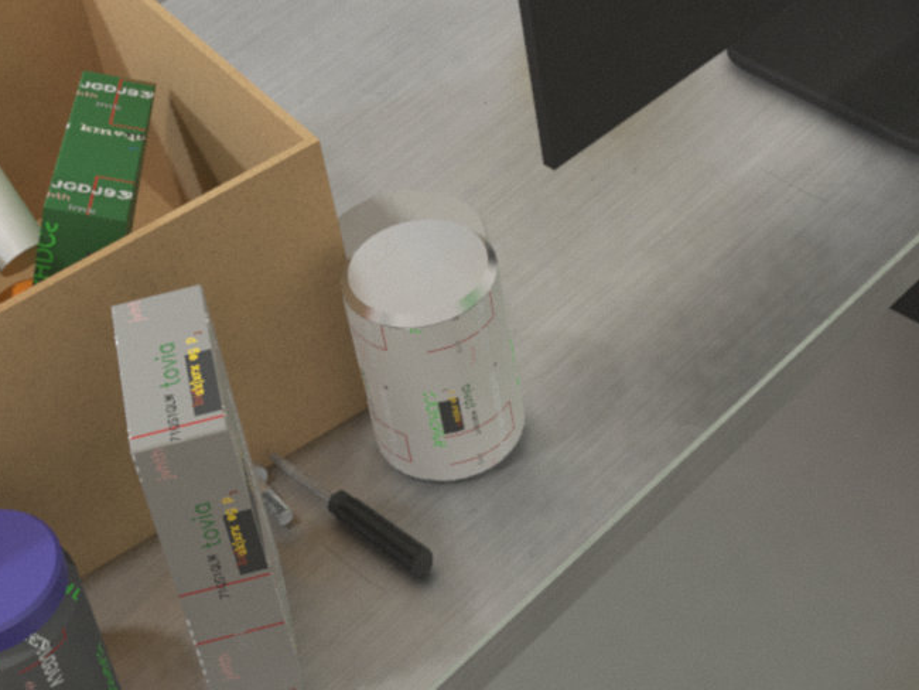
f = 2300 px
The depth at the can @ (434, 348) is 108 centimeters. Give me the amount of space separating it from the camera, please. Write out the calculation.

Distance ≈ 108.0 cm, as given
Answer: 108.0 cm
